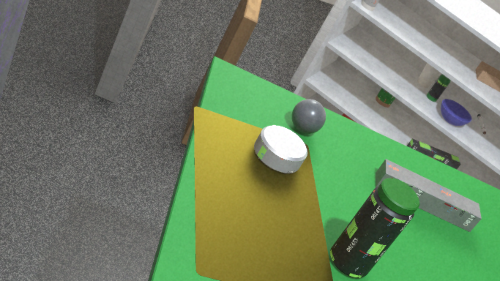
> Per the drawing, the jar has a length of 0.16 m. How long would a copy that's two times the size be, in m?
0.32 m
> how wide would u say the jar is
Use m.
approx. 0.065 m
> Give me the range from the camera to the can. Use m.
approx. 1.217 m
